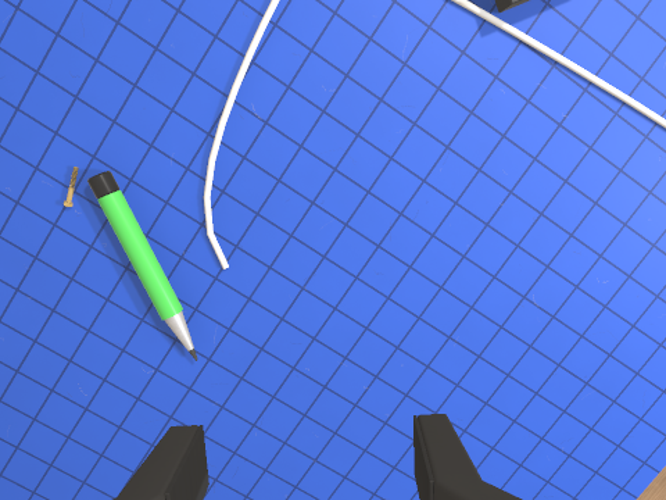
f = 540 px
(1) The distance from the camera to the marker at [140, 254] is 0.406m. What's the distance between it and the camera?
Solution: 0.406m
